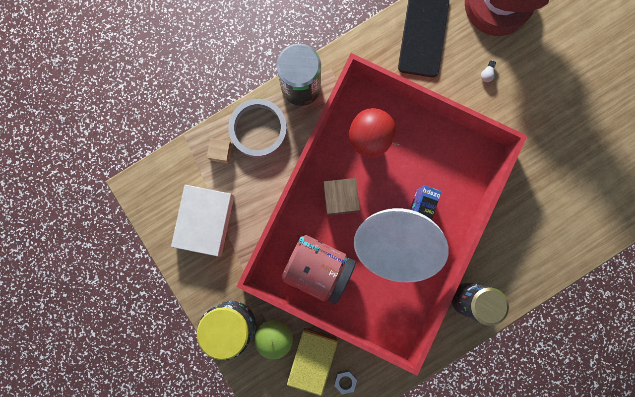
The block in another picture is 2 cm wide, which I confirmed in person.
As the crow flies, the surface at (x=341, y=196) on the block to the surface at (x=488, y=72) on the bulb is 32.2 cm.
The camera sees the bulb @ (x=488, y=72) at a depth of 98 cm.
